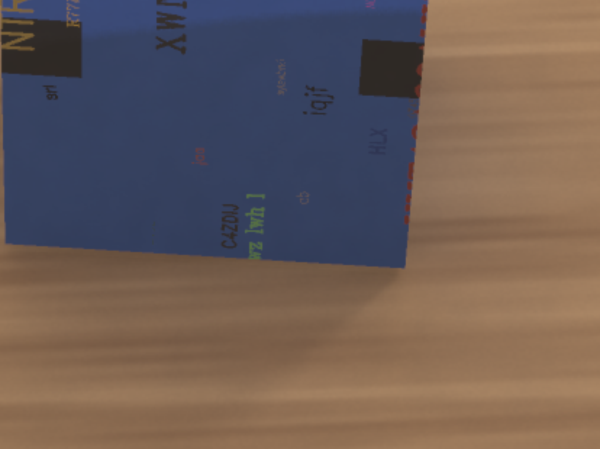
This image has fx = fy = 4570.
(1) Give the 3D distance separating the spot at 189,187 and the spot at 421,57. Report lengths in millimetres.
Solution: About 48 millimeters.
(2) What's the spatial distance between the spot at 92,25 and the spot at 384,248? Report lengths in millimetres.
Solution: About 67 millimeters.
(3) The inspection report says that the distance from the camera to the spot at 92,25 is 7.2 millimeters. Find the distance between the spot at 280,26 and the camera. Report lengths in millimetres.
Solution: About 676 millimeters.
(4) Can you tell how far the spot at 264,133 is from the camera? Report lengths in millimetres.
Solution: About 695 millimeters.
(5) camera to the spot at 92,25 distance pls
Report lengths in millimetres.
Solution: About 677 millimeters, going by the photo. Is 7.2 millimeters a typo?
